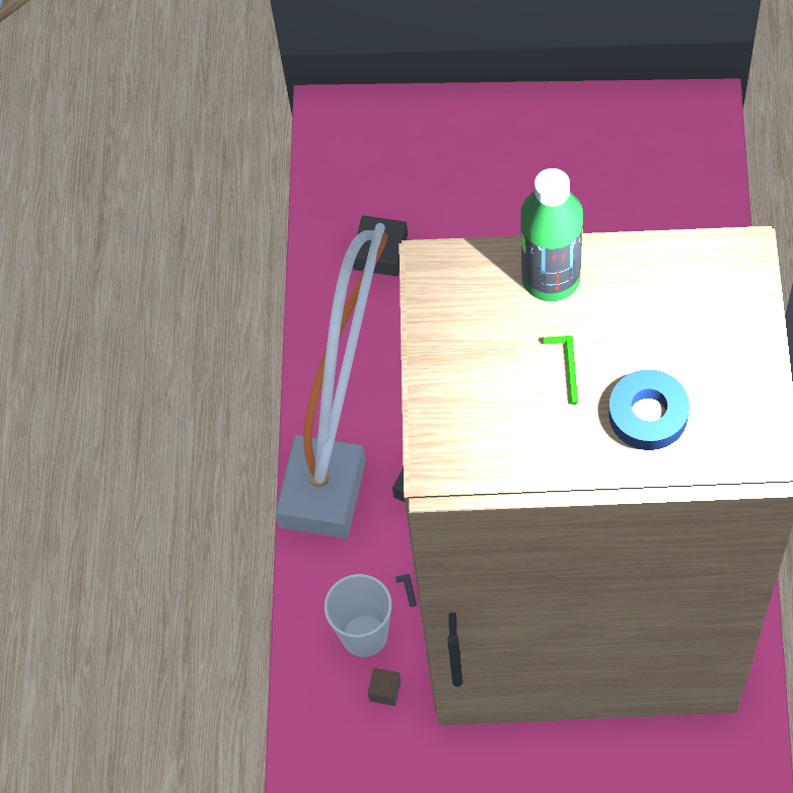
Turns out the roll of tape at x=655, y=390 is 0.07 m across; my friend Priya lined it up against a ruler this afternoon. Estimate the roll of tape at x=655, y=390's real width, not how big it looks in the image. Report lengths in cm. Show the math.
Real span ≈ 7.0 cm (your figure)
There's nothing to calculate: the width is 7.0 cm.
